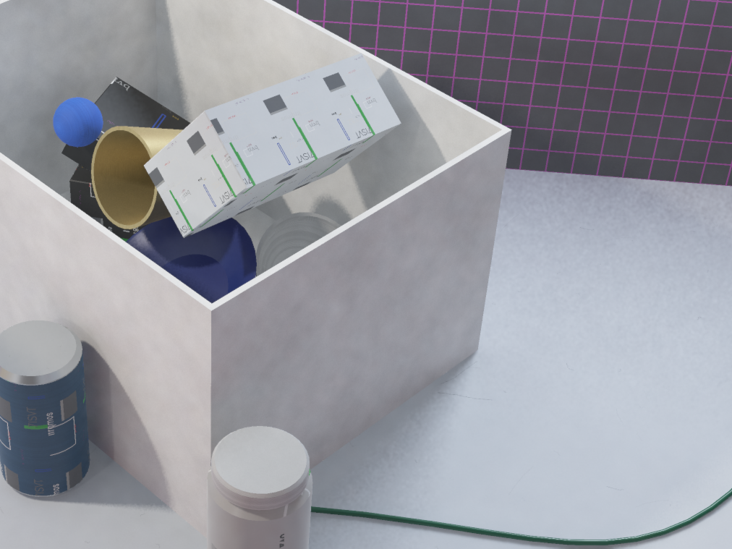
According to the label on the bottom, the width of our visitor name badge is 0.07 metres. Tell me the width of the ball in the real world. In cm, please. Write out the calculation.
Distance ≈ 122.4 cm
Edge pixels: (53, 122), (102, 122)
Apparent size = 102 − 53 = 49 px
Focal length ≈ 1540 px
Real size = distance × apparent size ÷ focal length = 122.4 × 49 ÷ 1540 = 3.9 cm
